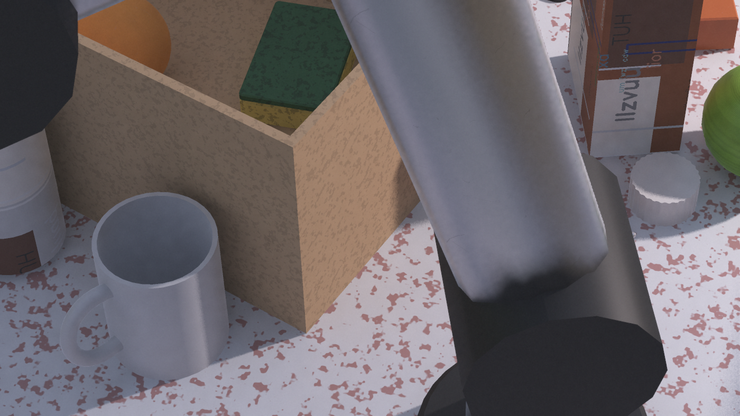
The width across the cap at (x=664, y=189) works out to 0.044 m.
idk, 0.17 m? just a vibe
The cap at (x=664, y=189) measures 0.044 m across.
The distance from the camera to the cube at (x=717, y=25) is 1.298 m.
